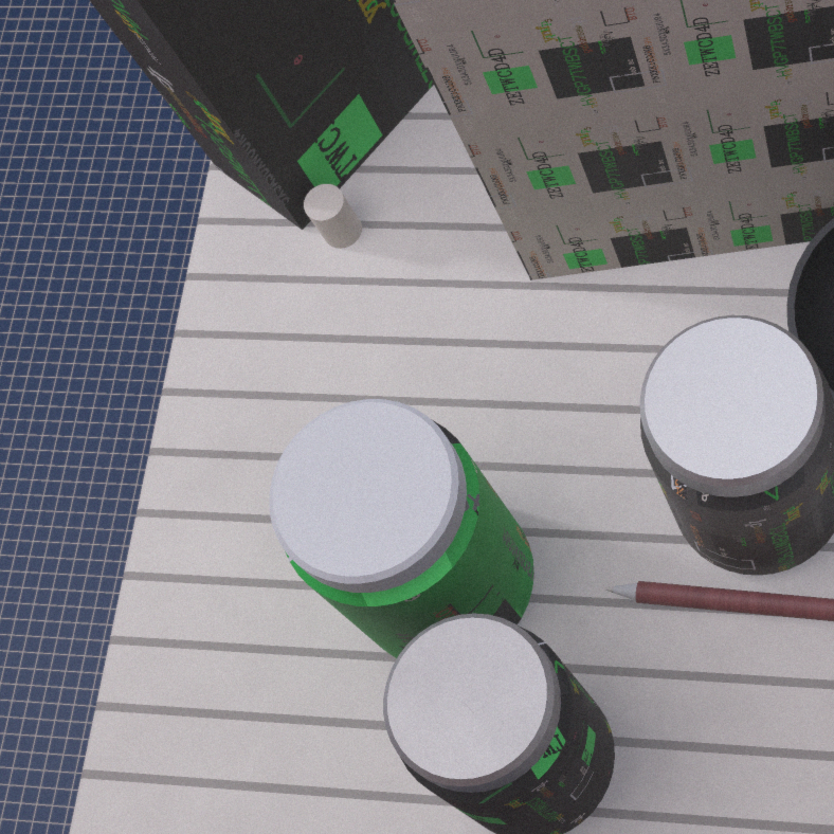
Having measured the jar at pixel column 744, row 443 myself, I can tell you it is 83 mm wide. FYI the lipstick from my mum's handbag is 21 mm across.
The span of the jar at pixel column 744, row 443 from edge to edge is 83 mm.
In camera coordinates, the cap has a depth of 961 mm.
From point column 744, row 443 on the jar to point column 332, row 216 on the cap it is 301 mm.
